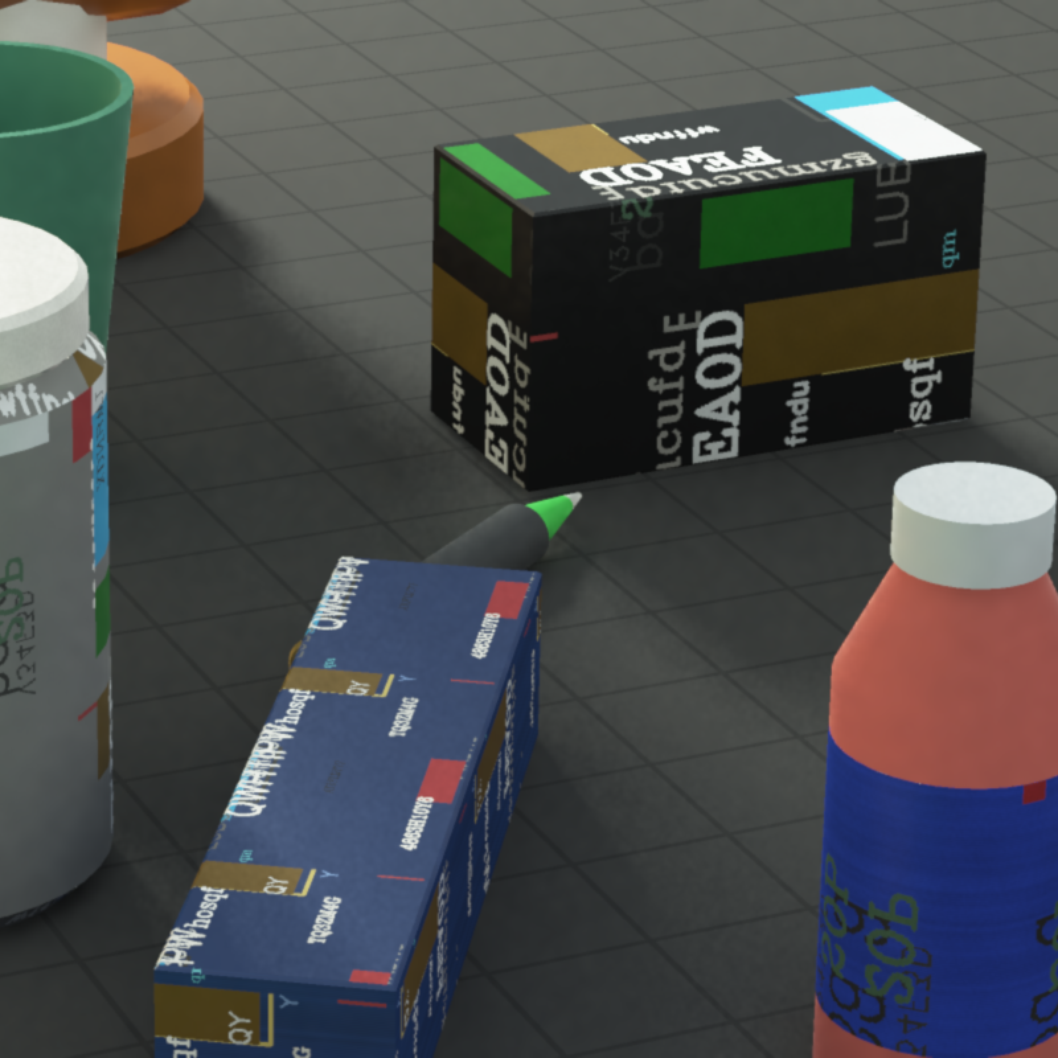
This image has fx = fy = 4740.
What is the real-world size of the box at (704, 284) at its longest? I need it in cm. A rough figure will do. 14
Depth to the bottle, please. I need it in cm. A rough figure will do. 88
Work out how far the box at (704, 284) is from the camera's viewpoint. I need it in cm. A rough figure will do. 119
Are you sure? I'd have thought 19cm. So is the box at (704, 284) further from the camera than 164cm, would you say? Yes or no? no
